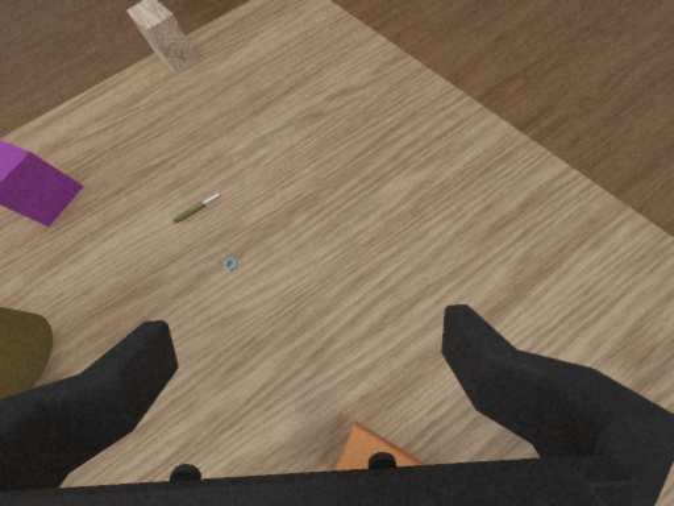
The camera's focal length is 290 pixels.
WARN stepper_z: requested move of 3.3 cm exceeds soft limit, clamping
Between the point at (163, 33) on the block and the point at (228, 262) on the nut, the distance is 30.6 cm.
